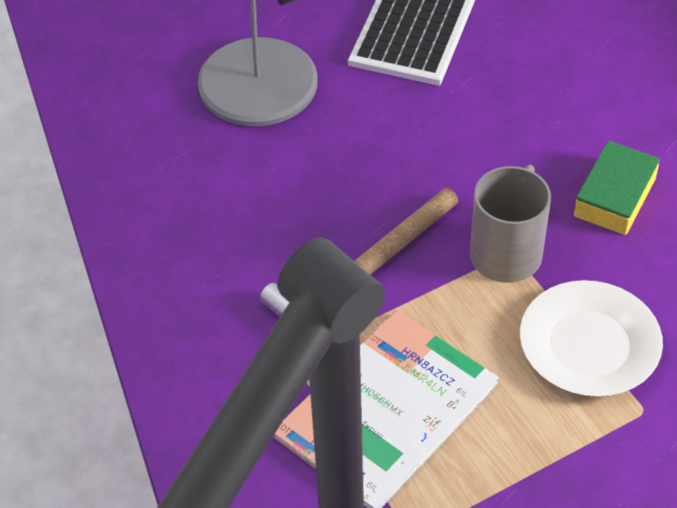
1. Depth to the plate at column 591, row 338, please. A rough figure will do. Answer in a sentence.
The plate at column 591, row 338 sits 6 ft from the camera.
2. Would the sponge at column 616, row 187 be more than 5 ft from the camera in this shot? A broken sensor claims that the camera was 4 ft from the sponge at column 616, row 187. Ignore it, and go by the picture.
Yes
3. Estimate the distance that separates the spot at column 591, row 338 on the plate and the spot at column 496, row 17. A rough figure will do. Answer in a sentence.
In the real scene, the spot at column 591, row 338 on the plate and the spot at column 496, row 17 are separated by 2 ft, point to point.
